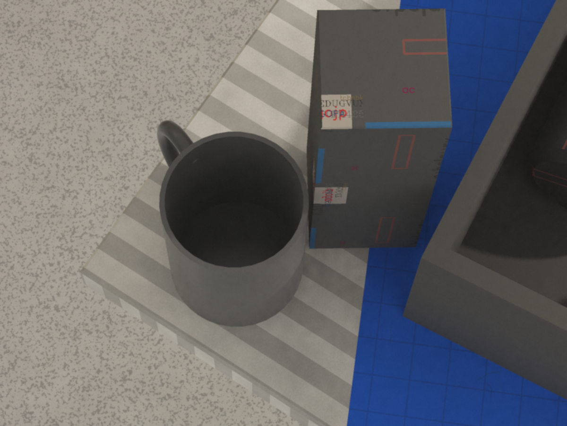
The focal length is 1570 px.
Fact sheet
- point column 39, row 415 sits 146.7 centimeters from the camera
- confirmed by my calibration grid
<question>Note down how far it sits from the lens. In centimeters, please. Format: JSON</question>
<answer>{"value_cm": 146.7}</answer>
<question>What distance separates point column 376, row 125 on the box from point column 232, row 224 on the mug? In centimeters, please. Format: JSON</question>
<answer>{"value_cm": 17.8}</answer>
